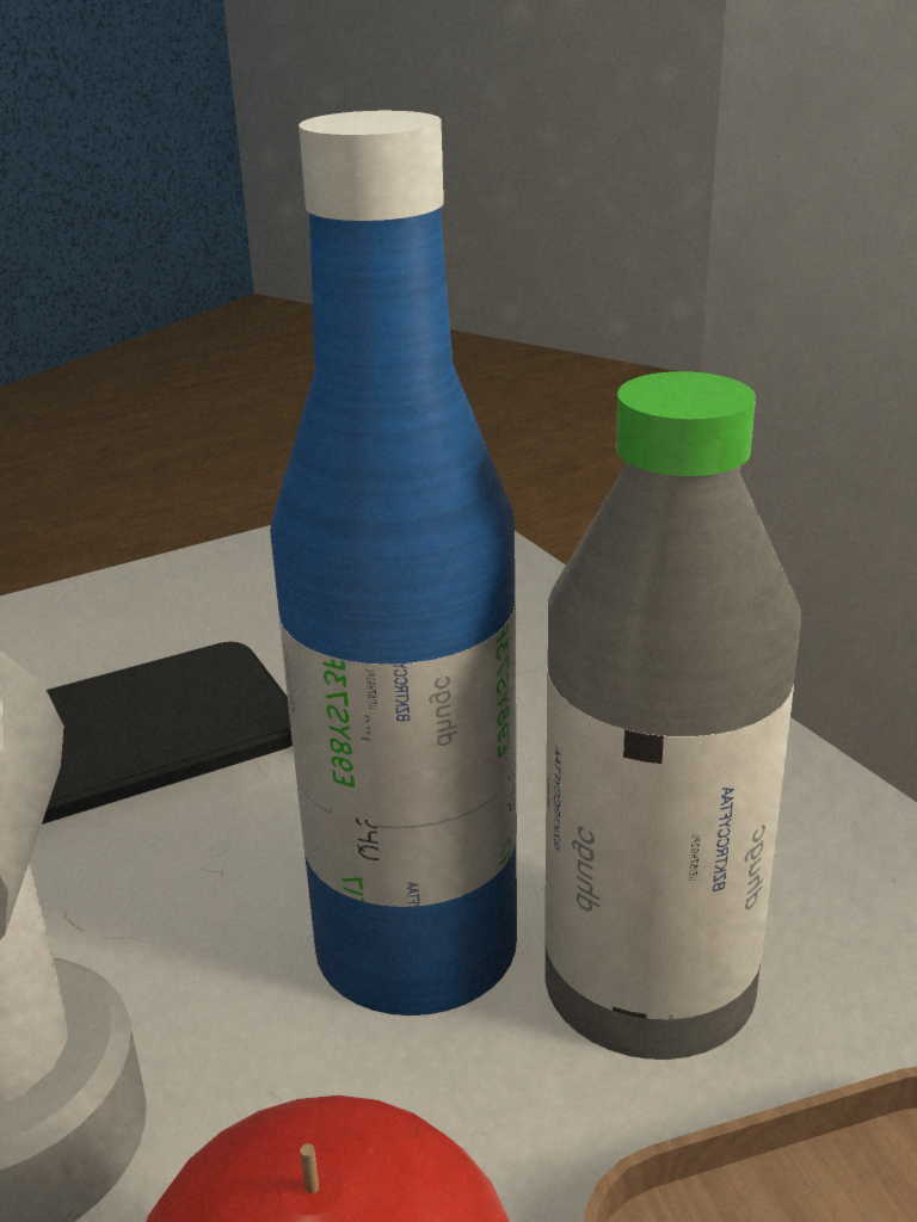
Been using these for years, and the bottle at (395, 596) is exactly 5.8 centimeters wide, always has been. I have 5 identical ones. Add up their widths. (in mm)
290 mm
